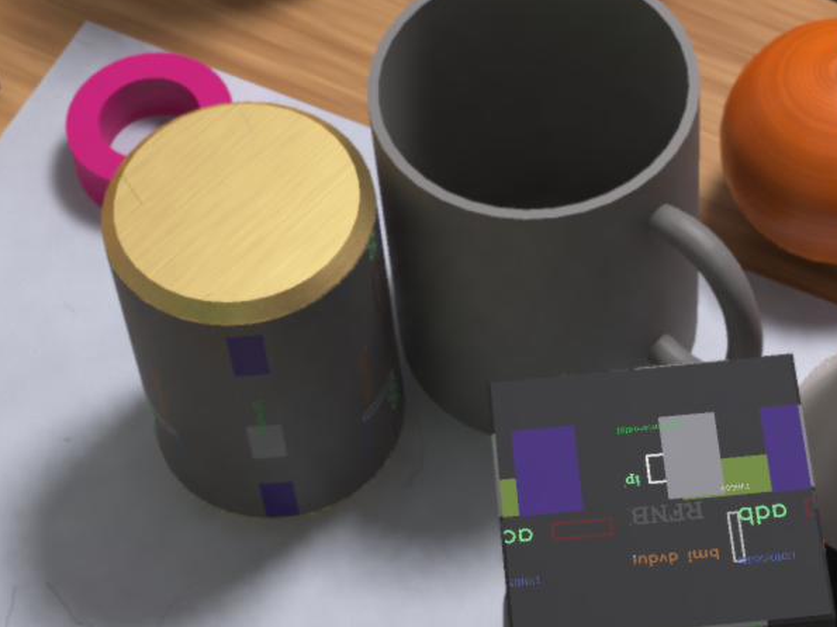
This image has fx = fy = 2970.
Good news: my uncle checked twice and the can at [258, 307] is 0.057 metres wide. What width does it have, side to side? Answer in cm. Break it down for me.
Real size ≈ 5.7 cm (from the question)
Answer: 5.7 cm
